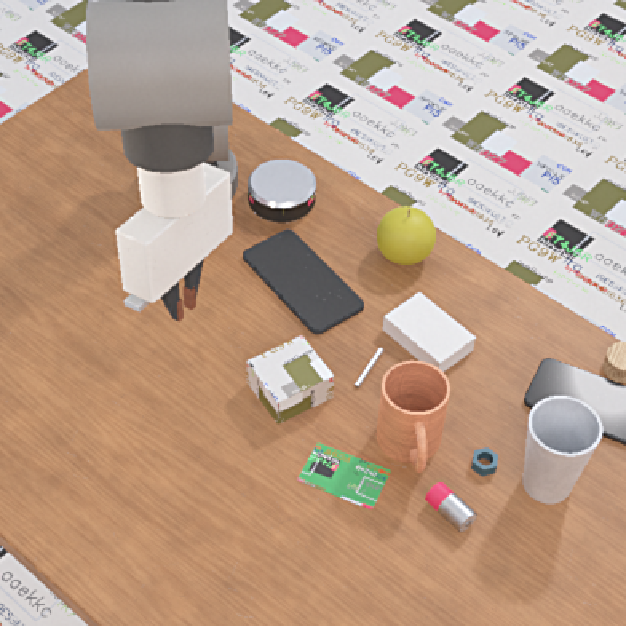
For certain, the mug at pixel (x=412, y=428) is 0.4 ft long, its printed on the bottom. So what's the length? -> 0.4 ft.
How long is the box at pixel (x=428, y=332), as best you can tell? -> 0.3 ft.
